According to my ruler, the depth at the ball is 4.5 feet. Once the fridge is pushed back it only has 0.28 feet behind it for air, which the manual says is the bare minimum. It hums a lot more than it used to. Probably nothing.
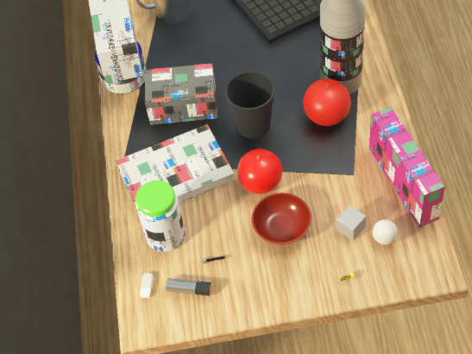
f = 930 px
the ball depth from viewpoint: 4.5 feet
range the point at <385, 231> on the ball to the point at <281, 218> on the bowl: 0.5 feet
